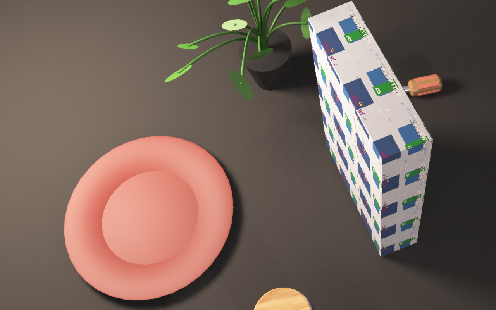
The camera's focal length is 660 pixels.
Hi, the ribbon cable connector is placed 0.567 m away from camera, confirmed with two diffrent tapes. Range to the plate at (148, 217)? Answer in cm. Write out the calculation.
Physical size: about 25.7 cm
Edges: (69, 257), (227, 178)
Size in the image = sqrt((227 - 69)^2 + (257 - 178)^2) = 177 px
Depth = focal length * physical size / size in the image = 660 * 25.7 / 177 = 95.8 cm
